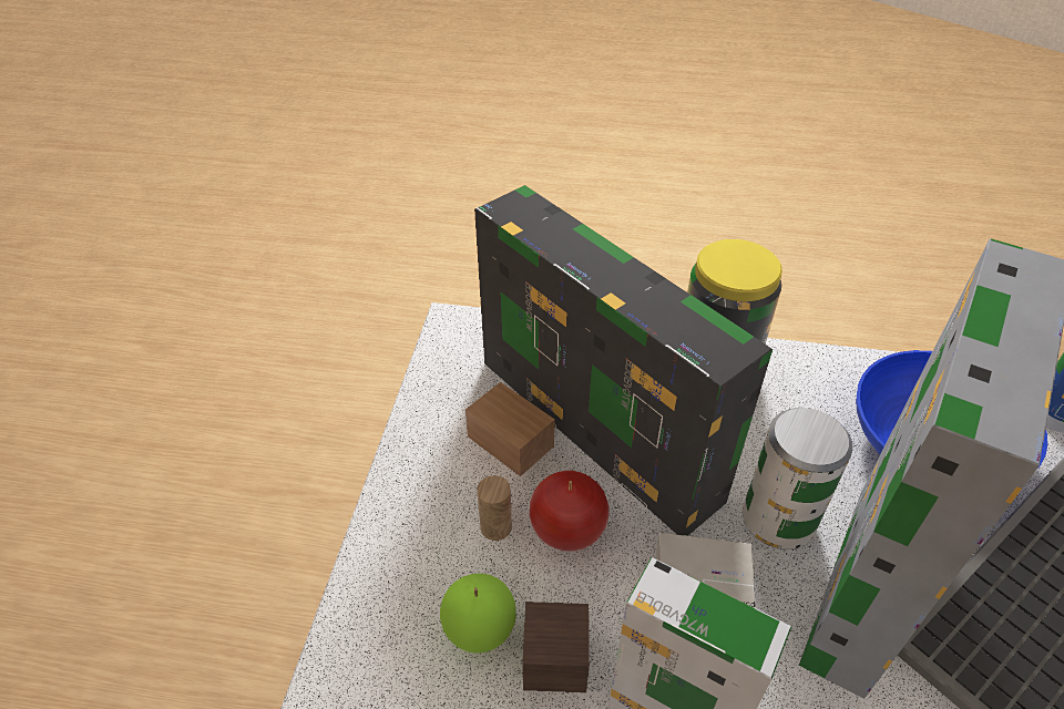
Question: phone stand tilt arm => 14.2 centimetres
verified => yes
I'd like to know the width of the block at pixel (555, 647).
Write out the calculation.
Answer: Distance from the camera ≈ 59.0 cm
Edges: (523, 646), (589, 648)
Apparent size = √((589 - 523)² + (648 - 646)²) = 66 px
Focal length ≈ 790 px
Real size = distance from the camera × apparent size / focal length = 59.0 × 66 / 790 = 4.9 cm
